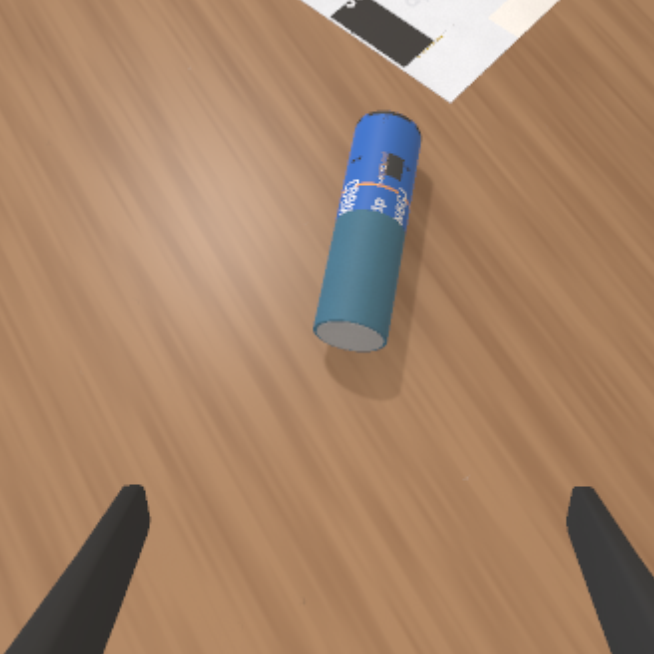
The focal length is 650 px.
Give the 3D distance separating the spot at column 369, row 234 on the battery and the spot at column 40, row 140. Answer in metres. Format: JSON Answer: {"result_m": 0.12}
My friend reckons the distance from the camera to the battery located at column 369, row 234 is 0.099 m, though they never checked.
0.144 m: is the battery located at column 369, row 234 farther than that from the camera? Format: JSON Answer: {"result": true}
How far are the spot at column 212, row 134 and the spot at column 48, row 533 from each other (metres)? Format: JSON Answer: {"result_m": 0.134}
